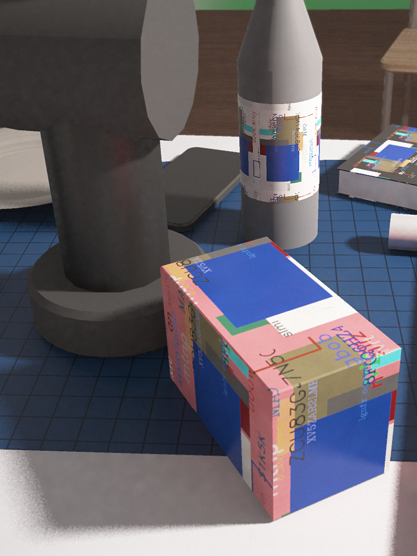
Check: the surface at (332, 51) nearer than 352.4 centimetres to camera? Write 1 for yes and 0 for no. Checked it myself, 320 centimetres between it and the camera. 1
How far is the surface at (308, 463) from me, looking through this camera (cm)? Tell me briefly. The surface at (308, 463) is at a depth of 28.6 centimetres.
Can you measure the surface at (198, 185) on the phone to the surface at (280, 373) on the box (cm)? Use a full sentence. The 3D distance between the surface at (198, 185) on the phone and the surface at (280, 373) on the box comes to 29.4 centimetres.
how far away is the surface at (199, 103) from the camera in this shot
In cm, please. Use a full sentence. The surface at (199, 103) has a depth from the camera of 272.1 centimetres.
